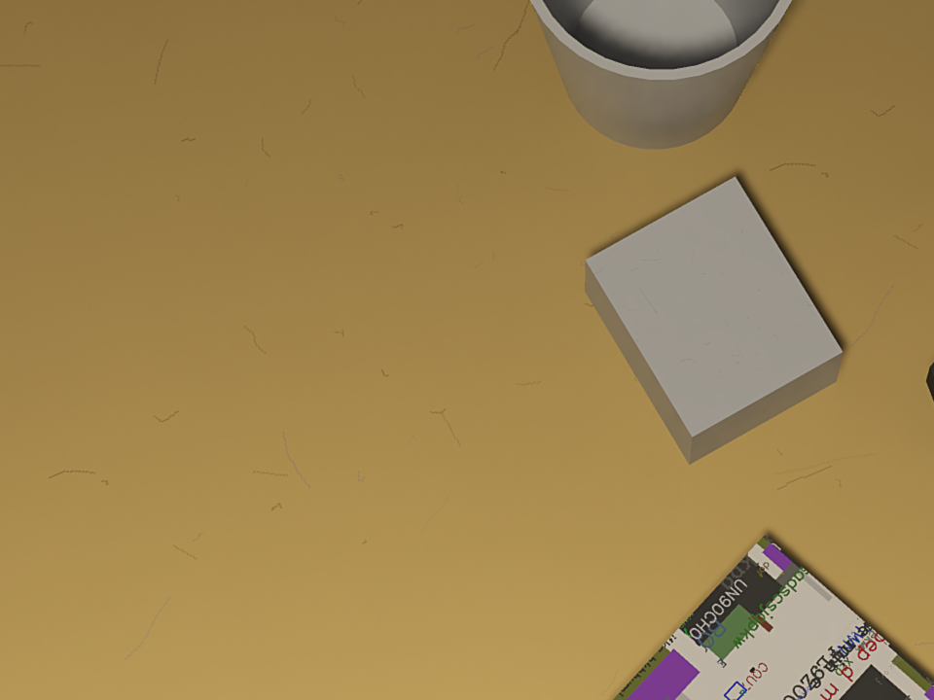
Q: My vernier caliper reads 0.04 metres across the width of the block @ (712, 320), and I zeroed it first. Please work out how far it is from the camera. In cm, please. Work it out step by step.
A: True span ~ 4.0 cm (given)
Edge pixels: (632, 368), (793, 271)
Span in pixels = sqrt((793 - 632)**2 + (368 - 271)**2) = 188 px
Focal length ~ 5130 px
Distance from the camera = focal length * true span / span in pixels = 5130 * 4.0 / 188 = 109.1 cm
